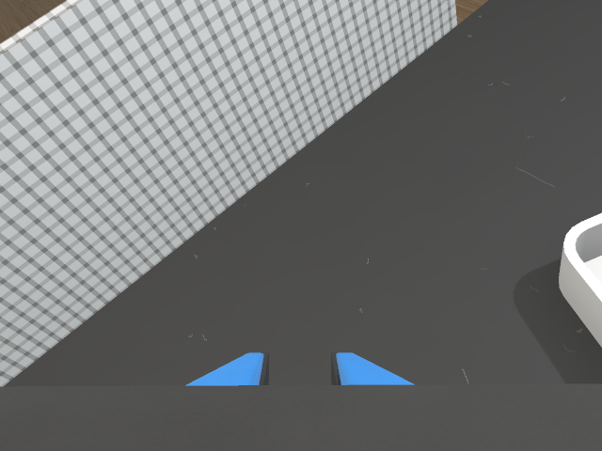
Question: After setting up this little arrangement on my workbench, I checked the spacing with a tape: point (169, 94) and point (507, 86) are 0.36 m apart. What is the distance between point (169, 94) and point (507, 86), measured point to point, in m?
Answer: 0.36 m

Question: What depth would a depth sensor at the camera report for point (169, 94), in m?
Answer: about 0.621 m

